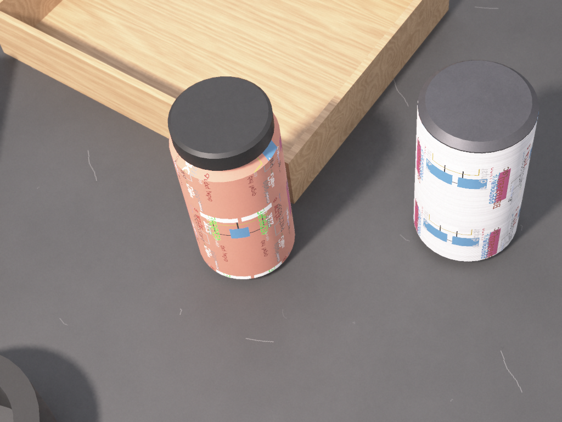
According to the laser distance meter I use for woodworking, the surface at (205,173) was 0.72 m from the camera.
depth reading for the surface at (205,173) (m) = 0.72
